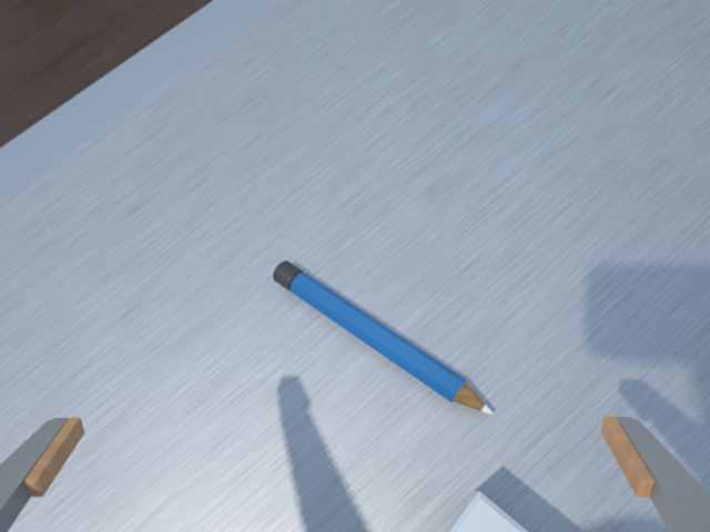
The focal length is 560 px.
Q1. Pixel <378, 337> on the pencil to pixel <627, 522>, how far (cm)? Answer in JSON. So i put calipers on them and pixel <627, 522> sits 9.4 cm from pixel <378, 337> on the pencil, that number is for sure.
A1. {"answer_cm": 9.4}

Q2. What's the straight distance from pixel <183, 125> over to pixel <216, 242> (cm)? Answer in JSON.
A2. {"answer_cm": 6.3}

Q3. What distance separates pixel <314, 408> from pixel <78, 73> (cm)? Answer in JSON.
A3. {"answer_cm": 154}

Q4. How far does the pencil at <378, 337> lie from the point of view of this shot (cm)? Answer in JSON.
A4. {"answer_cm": 19.2}

